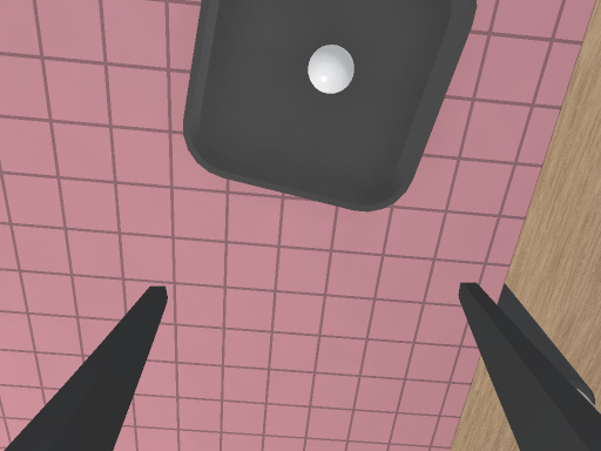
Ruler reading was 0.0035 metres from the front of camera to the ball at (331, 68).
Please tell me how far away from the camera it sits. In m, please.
That 0.0035 metres doesn't fit this picture. I'd estimate 0.361 metres.
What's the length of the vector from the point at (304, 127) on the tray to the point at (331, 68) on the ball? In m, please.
around 0.072 metres
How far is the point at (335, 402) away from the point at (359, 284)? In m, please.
around 0.178 metres
